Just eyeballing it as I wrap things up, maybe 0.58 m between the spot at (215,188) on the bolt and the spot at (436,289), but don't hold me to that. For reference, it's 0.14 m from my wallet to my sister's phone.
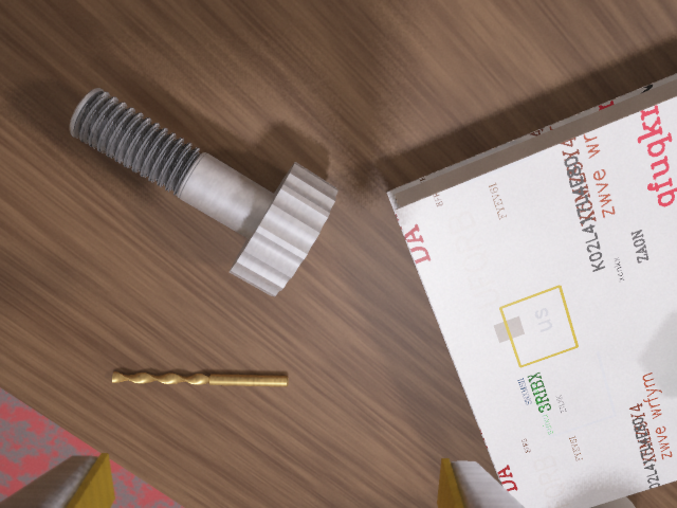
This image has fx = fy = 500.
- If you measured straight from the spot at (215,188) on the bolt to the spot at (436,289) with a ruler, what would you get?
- about 0.072 m
